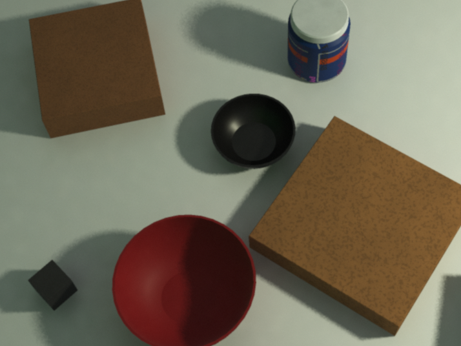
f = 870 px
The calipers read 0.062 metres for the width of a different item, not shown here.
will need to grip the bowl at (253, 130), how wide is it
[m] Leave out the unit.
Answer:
0.107
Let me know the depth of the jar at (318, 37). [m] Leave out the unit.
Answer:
1.131
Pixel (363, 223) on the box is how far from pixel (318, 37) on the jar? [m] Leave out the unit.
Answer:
0.249
